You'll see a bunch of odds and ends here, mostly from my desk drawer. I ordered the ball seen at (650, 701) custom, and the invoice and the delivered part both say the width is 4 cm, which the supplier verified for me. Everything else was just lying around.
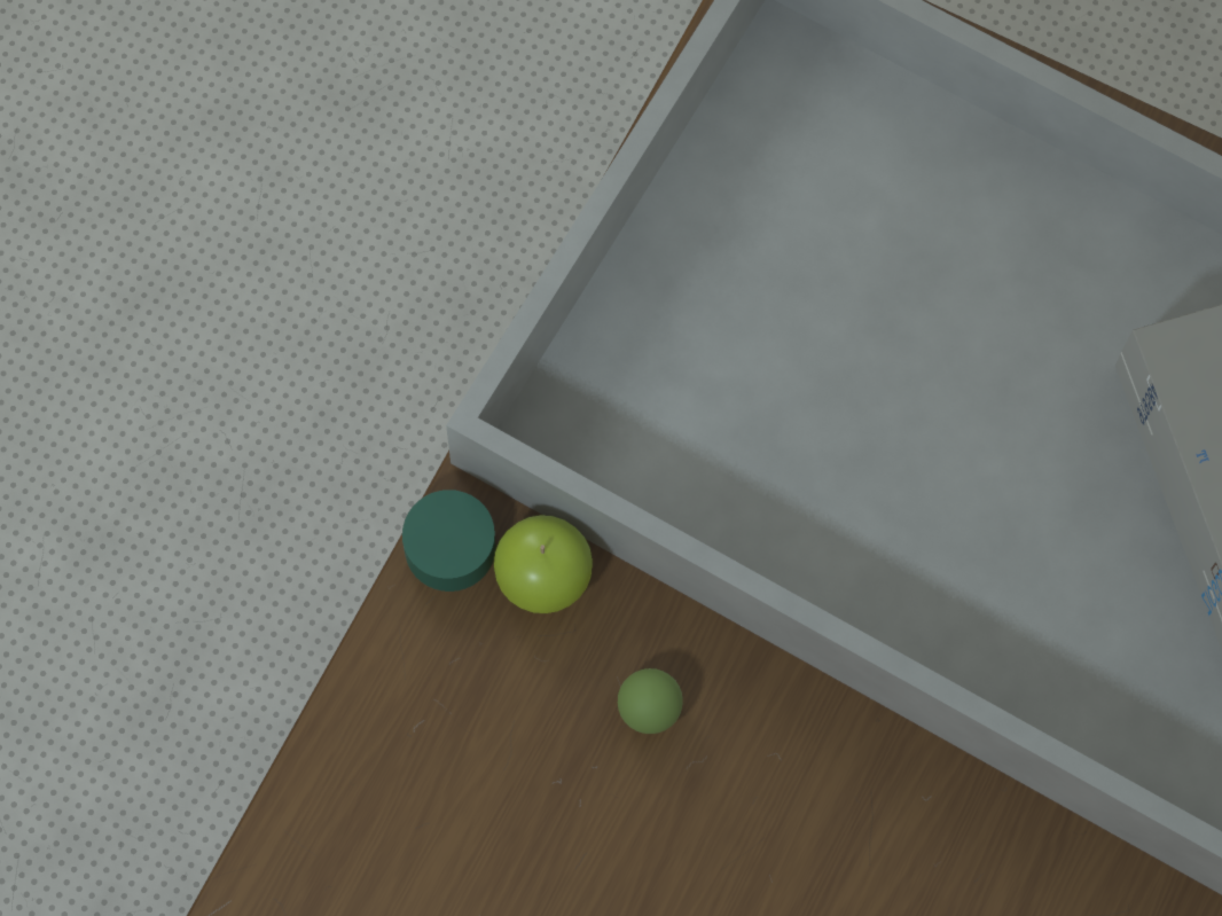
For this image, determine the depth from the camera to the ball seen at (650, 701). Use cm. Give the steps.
Real size ≈ 4.0 cm (your figure)
Opposite edges: (618, 701), (682, 701)
Size in the image = 682 - 618 = 64 px
Focal length ≈ 3070 px
Depth = focal length · real size / size in the image = 3070 · 4.0 / 64 = 191.9 cm
